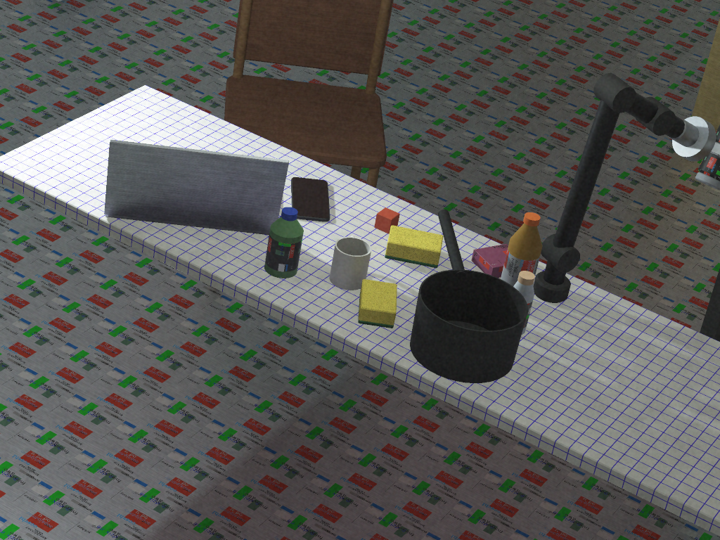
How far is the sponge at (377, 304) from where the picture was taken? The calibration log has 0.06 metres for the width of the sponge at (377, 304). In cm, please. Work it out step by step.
Physical size = 6.0 cm (your figure)
Opposite edges: (359, 301), (395, 306)
Apparent size = √((395 − 359)² + (306 − 301)²) = 36 px
Focal length ≈ 1790 px
Distance from the camera = focal length × physical size ÷ apparent size = 1790 × 6.0 ÷ 36 = 298.3 cm
